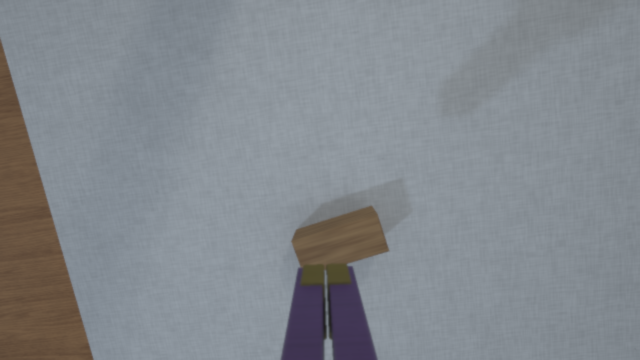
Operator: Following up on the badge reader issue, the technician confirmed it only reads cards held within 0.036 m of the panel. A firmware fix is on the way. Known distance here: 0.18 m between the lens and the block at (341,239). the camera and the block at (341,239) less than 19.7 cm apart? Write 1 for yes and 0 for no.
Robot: 1
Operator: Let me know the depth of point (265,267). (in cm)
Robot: 21.6 cm
